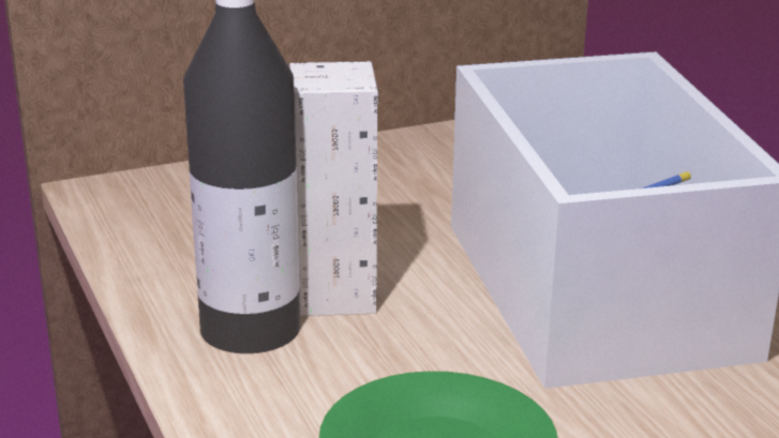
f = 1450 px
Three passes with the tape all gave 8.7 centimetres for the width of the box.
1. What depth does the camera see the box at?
158.7 centimetres.
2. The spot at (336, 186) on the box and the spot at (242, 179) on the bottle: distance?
13.6 centimetres.
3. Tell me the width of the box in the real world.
8.7 centimetres.
